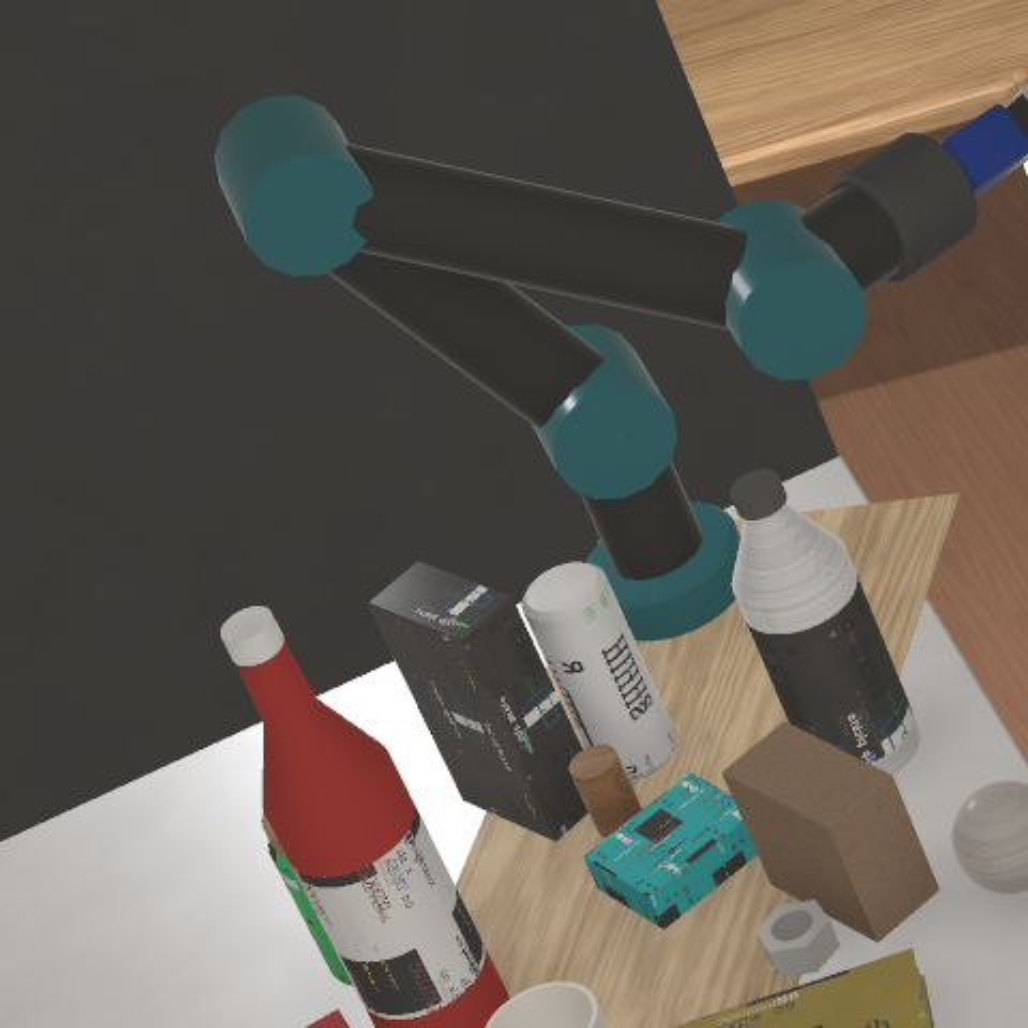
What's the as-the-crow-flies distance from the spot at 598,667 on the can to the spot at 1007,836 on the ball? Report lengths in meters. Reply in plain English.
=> The distance is about 0.31 meters.
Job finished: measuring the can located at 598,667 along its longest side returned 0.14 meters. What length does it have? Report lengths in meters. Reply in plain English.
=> 0.14 meters, as you mentioned.
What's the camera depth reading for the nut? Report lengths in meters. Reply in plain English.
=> The camera is 2.58 meters from the nut.
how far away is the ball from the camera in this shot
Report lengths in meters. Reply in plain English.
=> Depth: 2.54 meters.
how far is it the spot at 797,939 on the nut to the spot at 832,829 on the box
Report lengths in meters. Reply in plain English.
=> Straight line: 0.08 meters.
